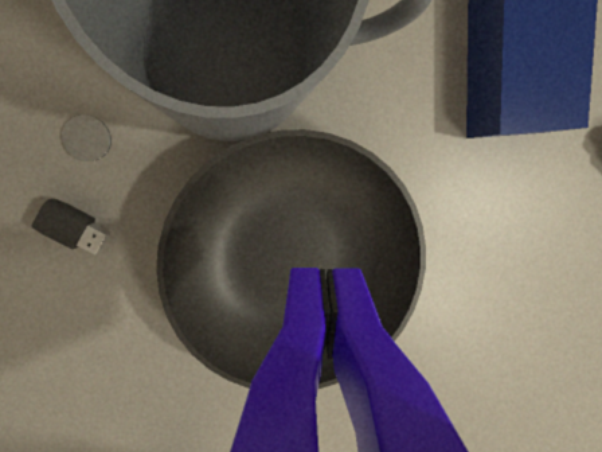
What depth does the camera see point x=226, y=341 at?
The depth is 18.4 cm.

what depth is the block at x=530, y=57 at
Approximately 17.6 cm.

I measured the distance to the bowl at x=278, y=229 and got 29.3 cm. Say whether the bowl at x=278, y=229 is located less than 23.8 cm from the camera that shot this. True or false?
False

